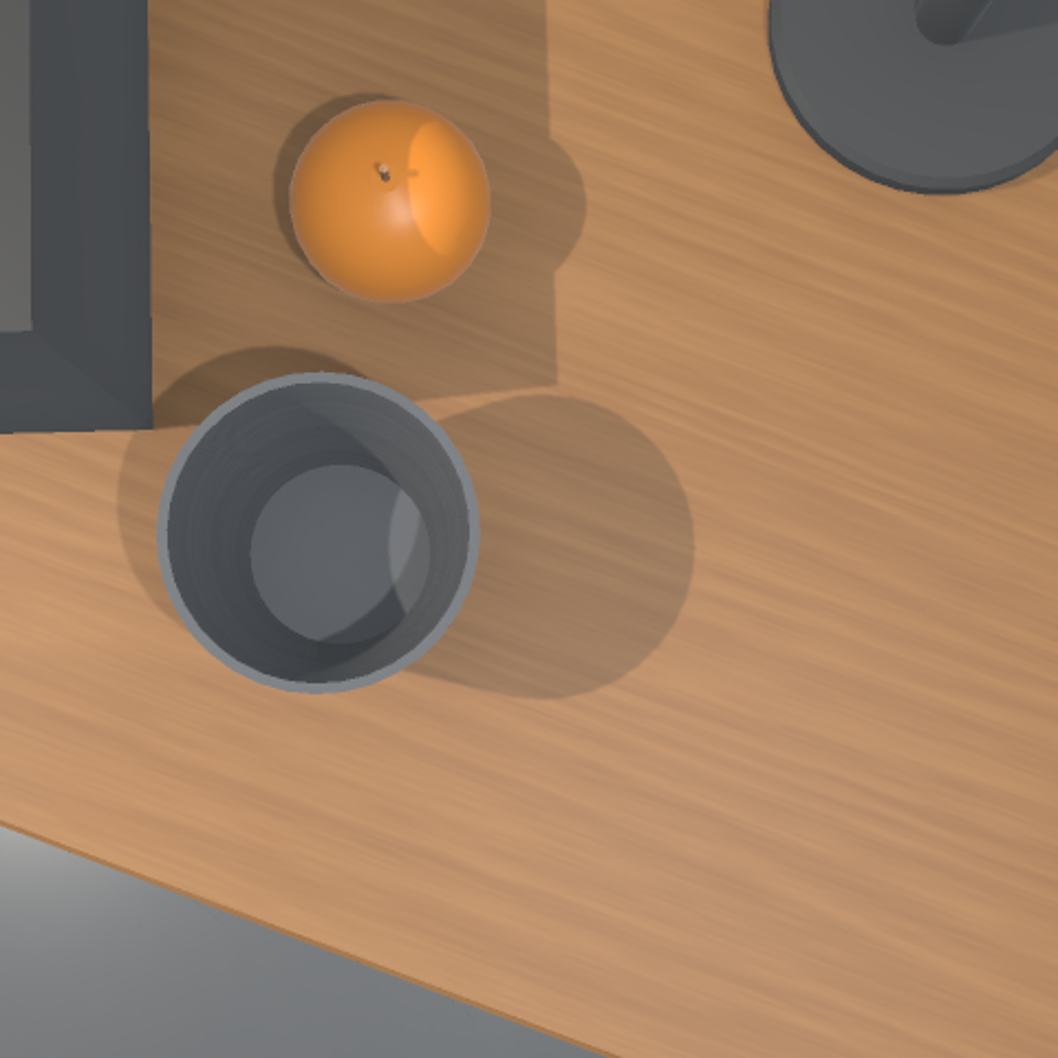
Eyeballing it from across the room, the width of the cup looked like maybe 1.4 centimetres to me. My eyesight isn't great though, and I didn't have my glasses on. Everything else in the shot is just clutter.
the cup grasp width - 9.1 centimetres
